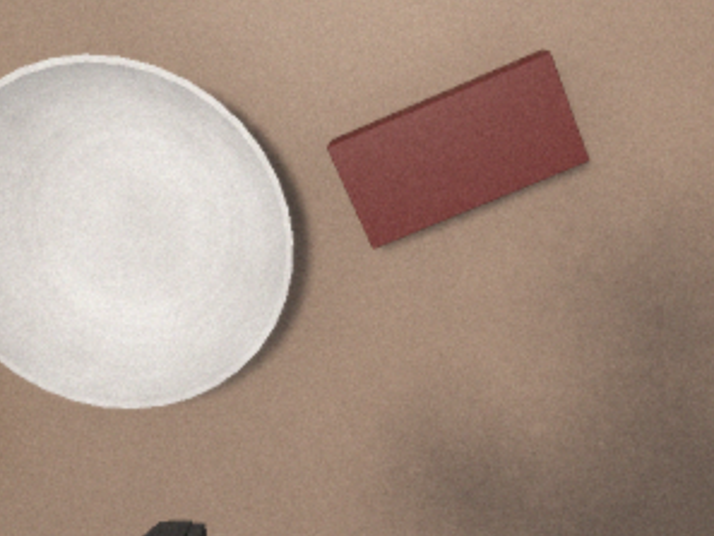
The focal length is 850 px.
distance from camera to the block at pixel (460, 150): 388 mm.
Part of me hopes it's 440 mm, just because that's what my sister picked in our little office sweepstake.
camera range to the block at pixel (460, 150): 388 mm.
